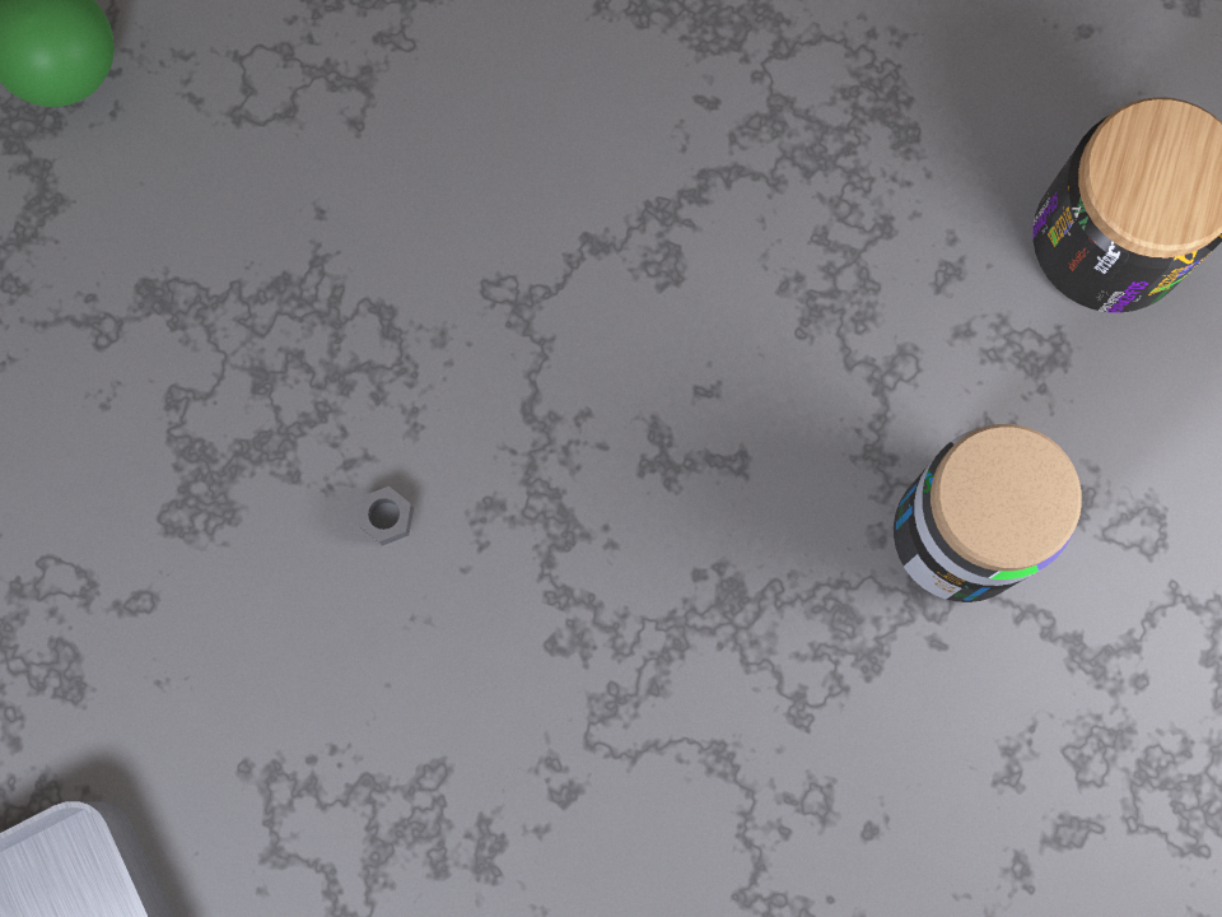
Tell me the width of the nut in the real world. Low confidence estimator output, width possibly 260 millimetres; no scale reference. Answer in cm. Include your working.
Depth ≈ 89.8 cm
Endpoints: (362, 497), (408, 534)
Size in the image = √((408 - 362)² + (534 - 497)²) = 59 px
Focal length ≈ 1740 px
Physical size = depth × size in the image / focal length = 89.8 × 59 / 1740 = 3.0 cm
